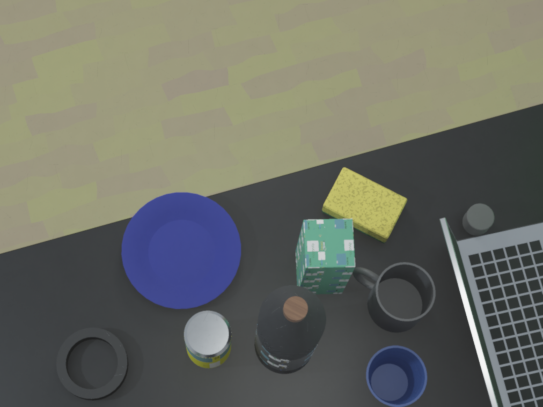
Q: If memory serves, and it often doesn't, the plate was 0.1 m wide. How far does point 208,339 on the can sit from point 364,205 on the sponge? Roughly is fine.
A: 0.3 m
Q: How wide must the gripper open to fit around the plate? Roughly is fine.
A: 0.2 m
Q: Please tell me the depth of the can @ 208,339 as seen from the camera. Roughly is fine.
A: 1.7 m
